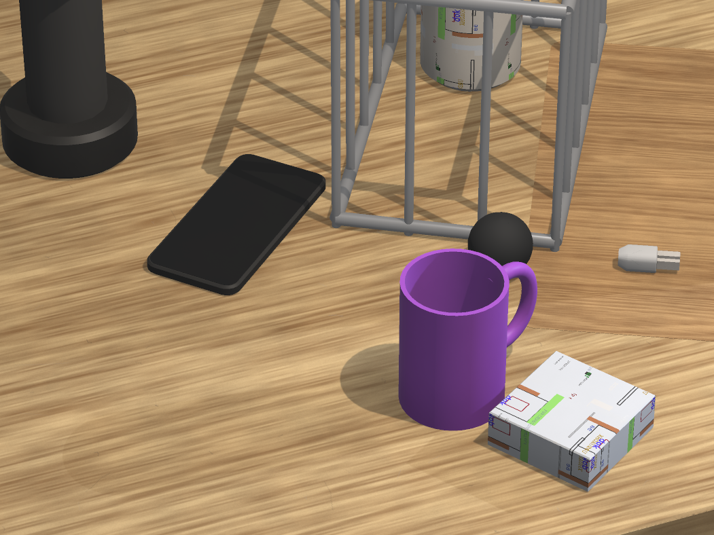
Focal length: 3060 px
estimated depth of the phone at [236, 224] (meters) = 2
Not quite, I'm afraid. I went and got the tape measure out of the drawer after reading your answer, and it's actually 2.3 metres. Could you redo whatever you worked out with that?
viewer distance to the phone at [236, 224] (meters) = 2.3
